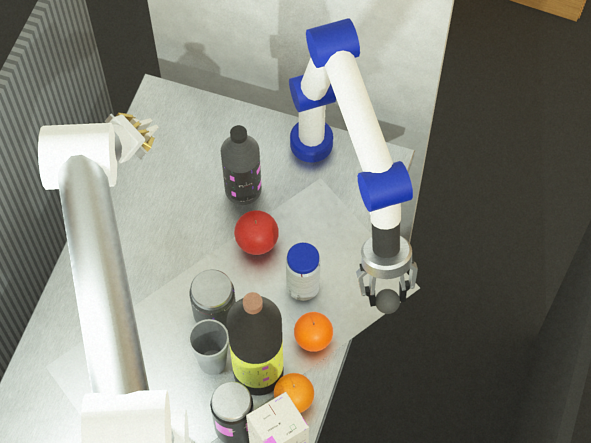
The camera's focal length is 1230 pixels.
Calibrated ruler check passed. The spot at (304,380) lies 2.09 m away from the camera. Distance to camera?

2.09 m.

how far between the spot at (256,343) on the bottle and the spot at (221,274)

About 0.23 m.

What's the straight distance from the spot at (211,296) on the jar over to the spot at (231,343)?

About 0.15 m.

